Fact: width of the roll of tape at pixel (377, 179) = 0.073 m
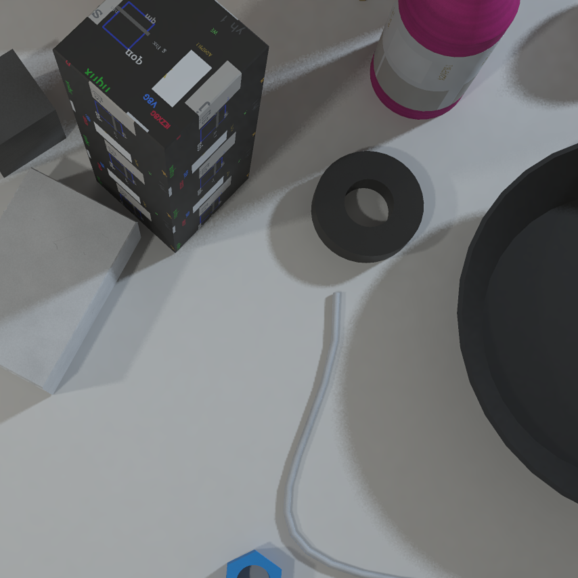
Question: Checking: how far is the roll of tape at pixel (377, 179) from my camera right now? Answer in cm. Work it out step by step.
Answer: Physical size = 7.3 cm (given)
Endpoints: (326, 246), (406, 166)
Size in pixels = sqrt((406 - 326)^2 + (246 - 166)^2) = 113 px
Focal length ≈ 950 px
Distance = focal length * physical size / size in pixels = 950 * 7.3 / 113 = 61.4 cm
